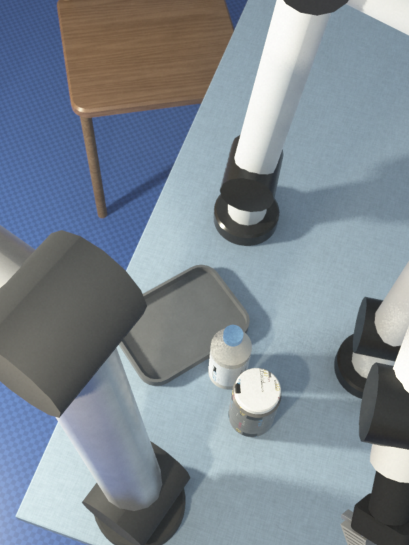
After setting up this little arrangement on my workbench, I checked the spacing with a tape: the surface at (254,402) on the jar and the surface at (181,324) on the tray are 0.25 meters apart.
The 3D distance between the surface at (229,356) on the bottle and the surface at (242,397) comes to 0.072 meters.
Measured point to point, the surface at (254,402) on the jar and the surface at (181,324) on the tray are 0.25 meters apart.
